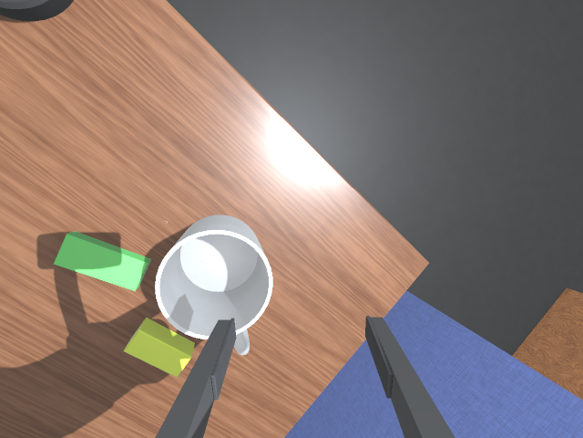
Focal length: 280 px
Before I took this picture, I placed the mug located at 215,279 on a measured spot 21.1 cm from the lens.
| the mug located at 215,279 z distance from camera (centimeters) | 21.1 |
